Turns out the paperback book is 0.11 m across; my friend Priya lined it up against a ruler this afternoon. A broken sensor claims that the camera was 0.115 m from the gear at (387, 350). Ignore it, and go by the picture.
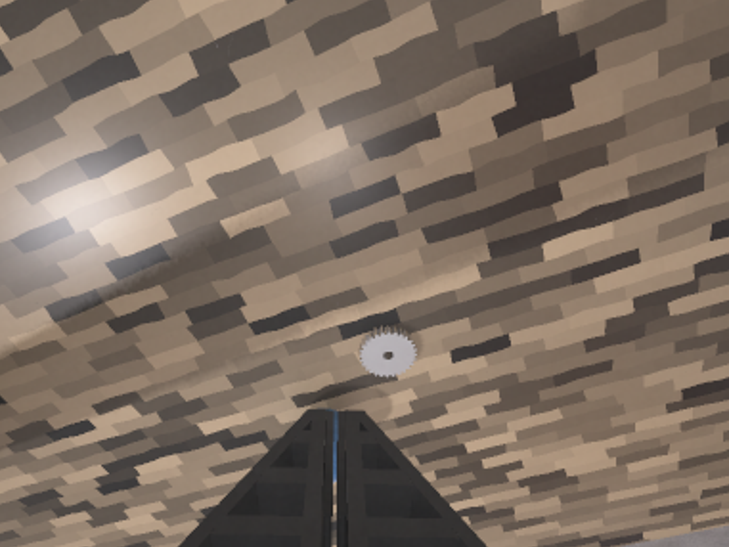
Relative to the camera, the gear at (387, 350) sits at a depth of 0.324 m.
